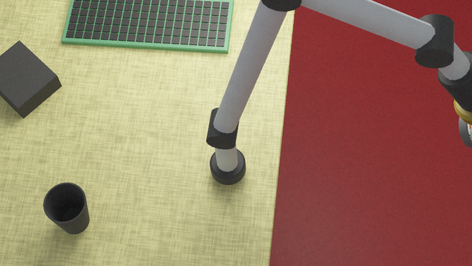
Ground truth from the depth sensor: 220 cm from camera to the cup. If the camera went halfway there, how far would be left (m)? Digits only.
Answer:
1.1
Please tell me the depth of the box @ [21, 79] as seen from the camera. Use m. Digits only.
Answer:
2.35
